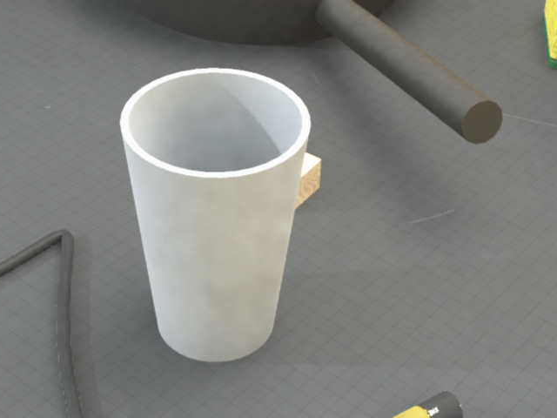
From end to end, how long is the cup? 4.9 inches
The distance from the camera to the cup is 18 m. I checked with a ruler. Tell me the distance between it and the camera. That 18 m doesn't fit this picture. I'd estimate 18 inches.
